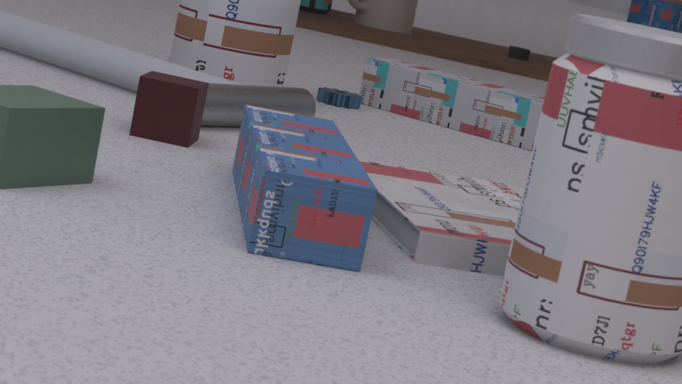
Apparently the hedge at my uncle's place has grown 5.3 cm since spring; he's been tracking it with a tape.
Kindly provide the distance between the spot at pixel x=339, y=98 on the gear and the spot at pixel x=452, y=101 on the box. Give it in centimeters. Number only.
8.6
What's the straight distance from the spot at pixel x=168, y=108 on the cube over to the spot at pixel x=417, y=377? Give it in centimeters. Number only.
37.6
